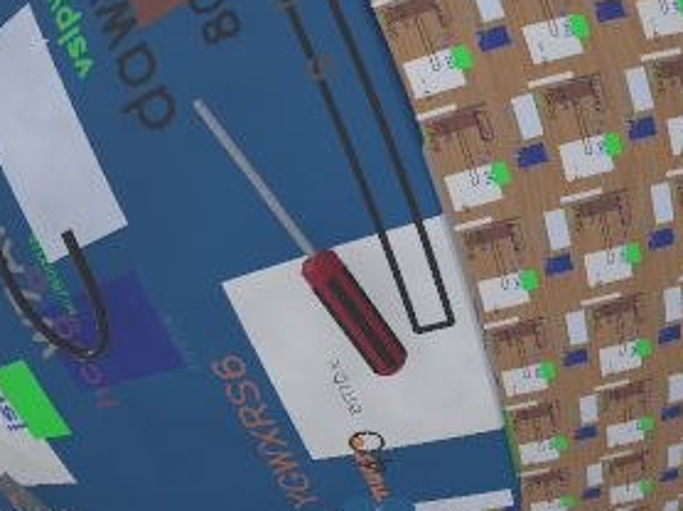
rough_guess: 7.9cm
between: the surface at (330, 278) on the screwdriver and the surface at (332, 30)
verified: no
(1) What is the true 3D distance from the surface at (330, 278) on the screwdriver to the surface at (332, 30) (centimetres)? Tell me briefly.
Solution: Roughly 10 cm in a straight line.
